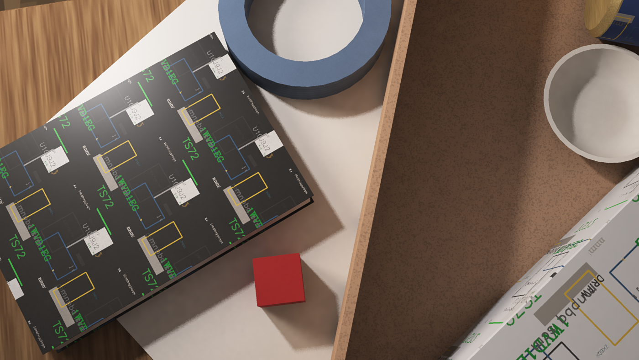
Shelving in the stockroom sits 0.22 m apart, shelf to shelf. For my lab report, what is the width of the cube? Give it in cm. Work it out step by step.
Depth ≈ 38.5 cm
Edge pixels: (254, 283), (302, 277)
Apparent size = √((302 − 254)² + (283 − 277)²) = 48 px
Focal length ≈ 680 px
Actual size = depth × apparent size / focal length = 38.5 × 48 / 680 = 2.7 cm
